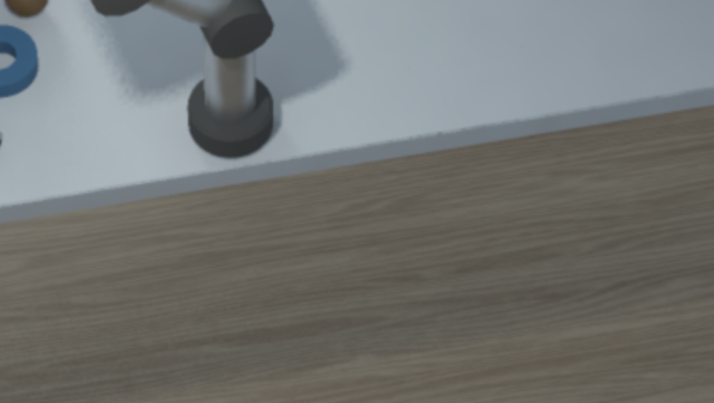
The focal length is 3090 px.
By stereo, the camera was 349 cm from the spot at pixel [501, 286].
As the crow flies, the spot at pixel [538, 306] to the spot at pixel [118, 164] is 78 cm.
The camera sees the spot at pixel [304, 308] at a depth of 347 cm.
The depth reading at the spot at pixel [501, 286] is 349 cm.
